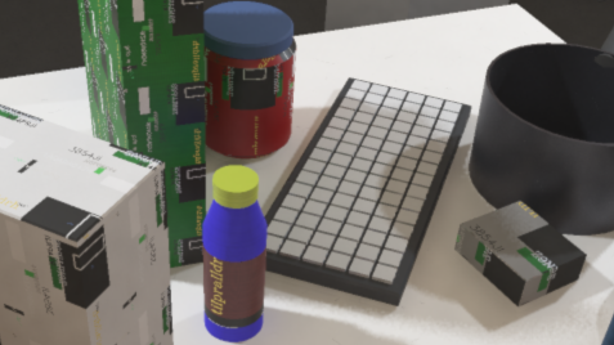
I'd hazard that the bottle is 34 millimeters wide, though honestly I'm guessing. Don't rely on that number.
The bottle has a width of 42 millimeters.
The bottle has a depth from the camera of 615 millimeters.
